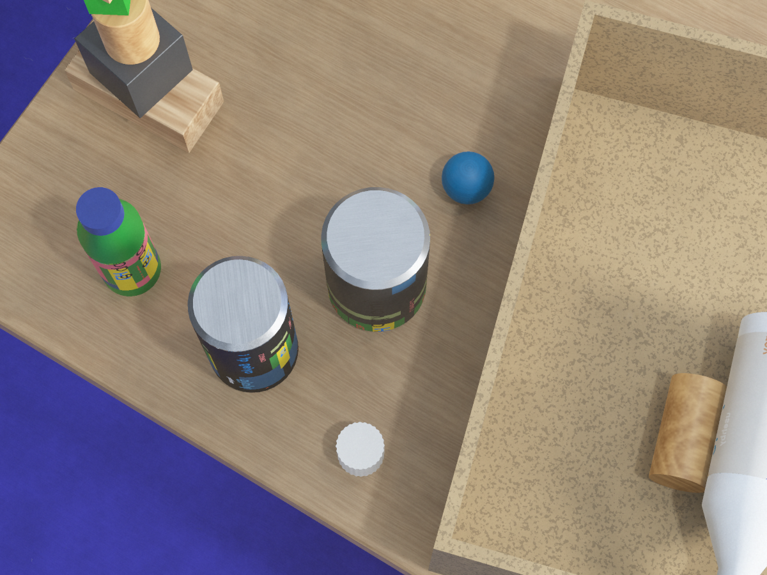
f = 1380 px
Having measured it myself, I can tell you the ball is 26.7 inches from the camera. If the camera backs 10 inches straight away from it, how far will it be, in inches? That would be 36.7 inches.
